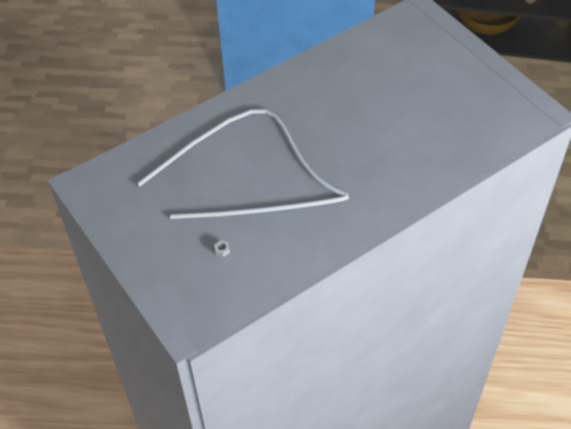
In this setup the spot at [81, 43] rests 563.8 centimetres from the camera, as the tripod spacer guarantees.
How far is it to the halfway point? It works out to 281.9 centimetres.
